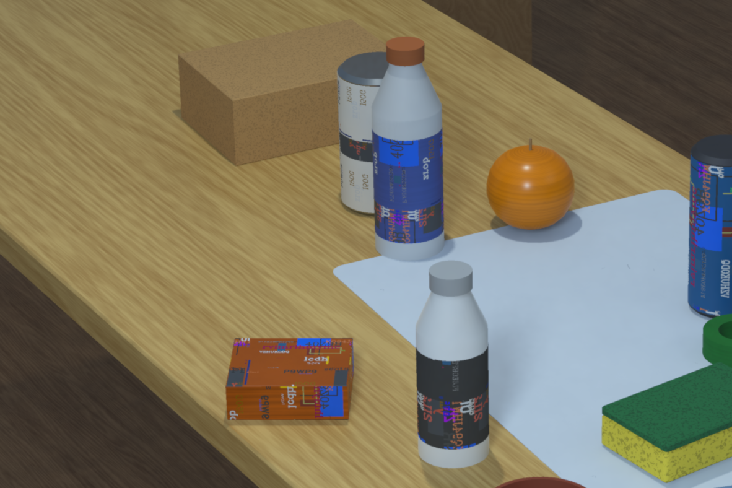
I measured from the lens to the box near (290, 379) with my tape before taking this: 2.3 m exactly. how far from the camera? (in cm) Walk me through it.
Distance = 230.0 cm (given)
There's nothing to calculate: the depth is 230.0 cm.
